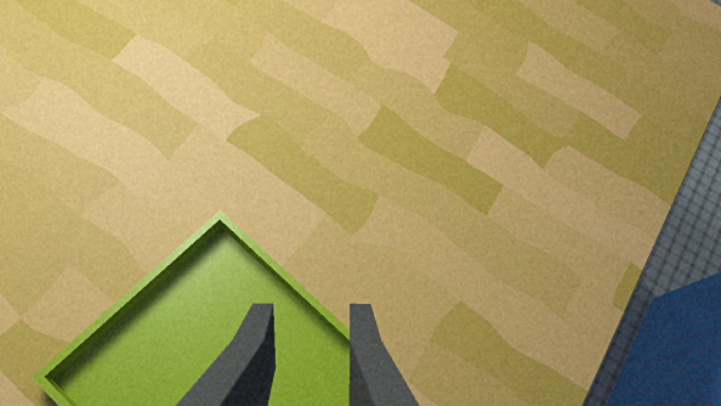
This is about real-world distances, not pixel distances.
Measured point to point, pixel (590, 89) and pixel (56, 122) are 46.6 centimeters apart.
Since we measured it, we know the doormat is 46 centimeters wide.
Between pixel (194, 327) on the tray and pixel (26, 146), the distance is 19.4 centimeters.
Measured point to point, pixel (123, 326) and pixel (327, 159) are 19.9 centimeters apart.
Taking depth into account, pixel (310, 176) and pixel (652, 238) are 29.7 centimeters apart.
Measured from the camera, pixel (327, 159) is 50.4 centimeters away.
